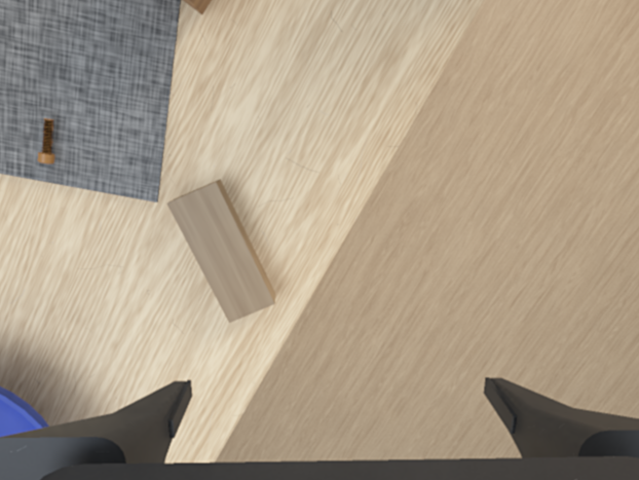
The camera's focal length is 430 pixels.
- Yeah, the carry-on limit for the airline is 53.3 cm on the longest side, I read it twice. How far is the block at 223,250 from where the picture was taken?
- It's 24.1 cm away.
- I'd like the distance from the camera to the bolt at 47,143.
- It's 22.9 cm away.
